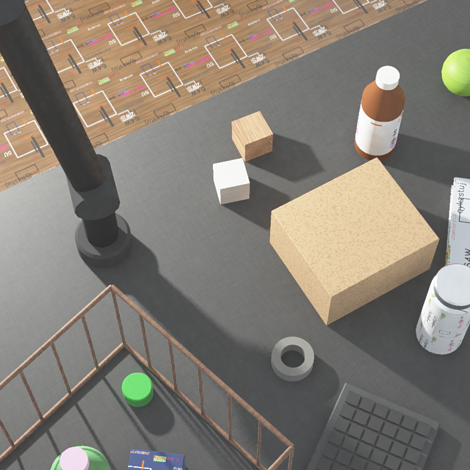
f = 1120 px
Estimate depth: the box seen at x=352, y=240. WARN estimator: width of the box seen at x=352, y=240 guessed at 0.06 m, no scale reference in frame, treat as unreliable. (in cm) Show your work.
True size ≈ 18.5 cm
Edges: (290, 272), (413, 205)
Size in pixels = √((413 − 290)² + (272 − 205)²) = 140 px
Depth = focal length × true size / size in pixels = 1120 × 18.5 / 140 = 148.0 cm
